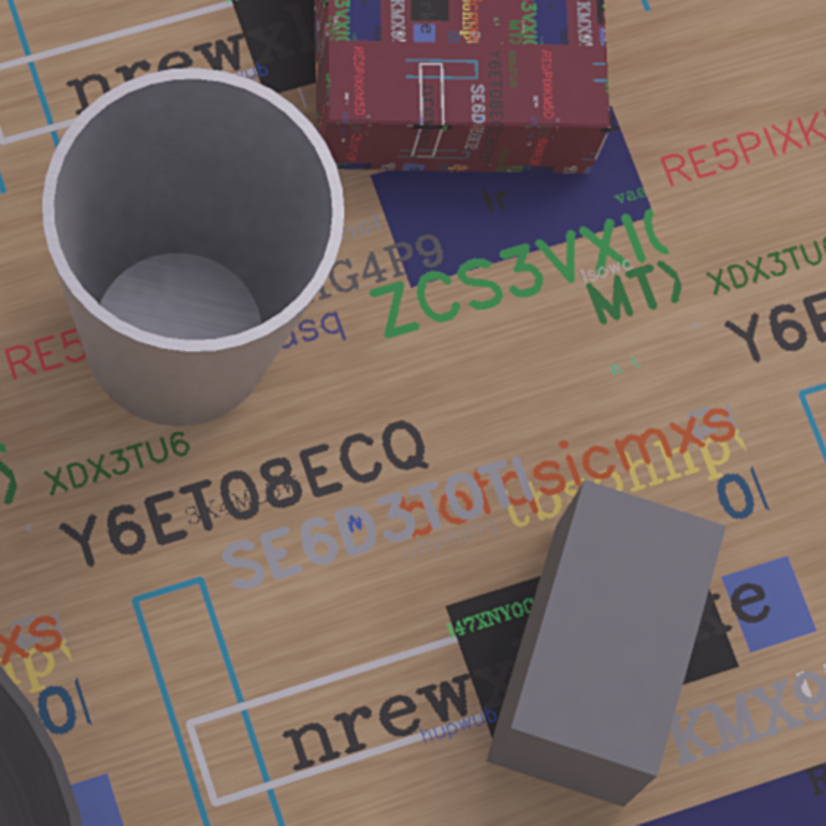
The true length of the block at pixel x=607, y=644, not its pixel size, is 8.5 centimetres.
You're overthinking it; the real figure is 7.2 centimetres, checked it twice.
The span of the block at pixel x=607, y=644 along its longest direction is 7.2 centimetres.
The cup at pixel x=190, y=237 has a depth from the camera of 77.5 centimetres.
